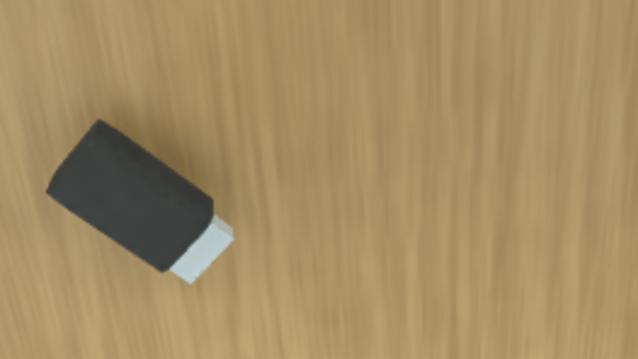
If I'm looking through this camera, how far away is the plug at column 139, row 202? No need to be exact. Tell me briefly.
The depth is 0.18 metres.
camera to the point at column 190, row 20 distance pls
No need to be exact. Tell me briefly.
It's about 0.17 metres away.
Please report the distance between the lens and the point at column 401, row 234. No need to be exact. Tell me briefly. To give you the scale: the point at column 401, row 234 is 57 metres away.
That 57 metres doesn't fit this picture. I'd estimate 0.21 metres.
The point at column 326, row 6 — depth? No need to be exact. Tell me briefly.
Somewhere near 0.18 metres.
